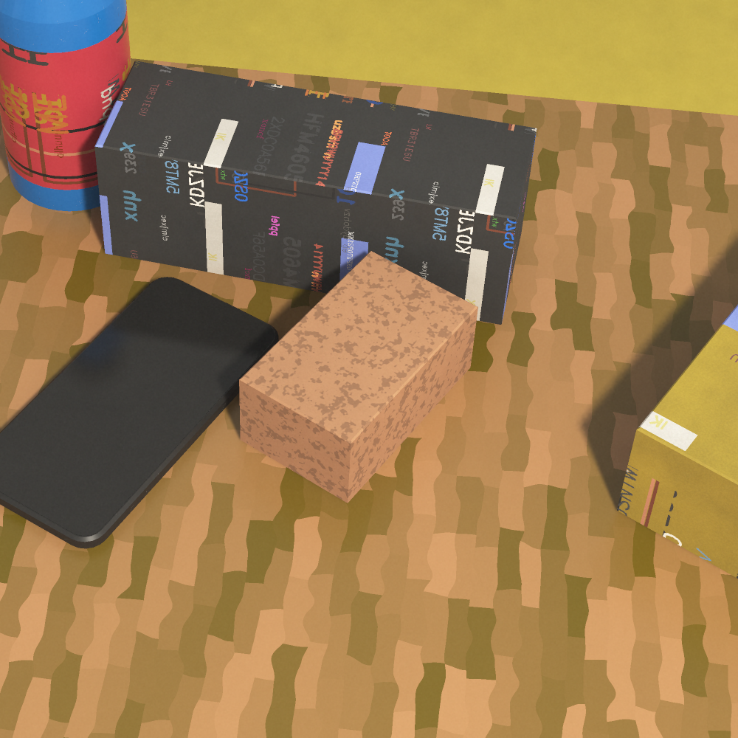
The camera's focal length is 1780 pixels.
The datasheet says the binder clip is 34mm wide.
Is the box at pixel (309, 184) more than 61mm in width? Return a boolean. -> true
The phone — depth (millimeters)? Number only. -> 821
